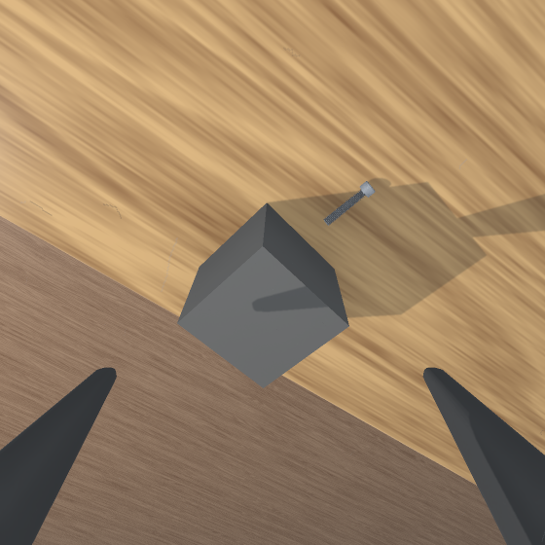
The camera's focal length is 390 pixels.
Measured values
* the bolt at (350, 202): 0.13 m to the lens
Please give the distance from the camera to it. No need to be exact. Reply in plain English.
Depth: 0.13 m.
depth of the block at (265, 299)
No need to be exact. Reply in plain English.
The depth is 0.11 m.
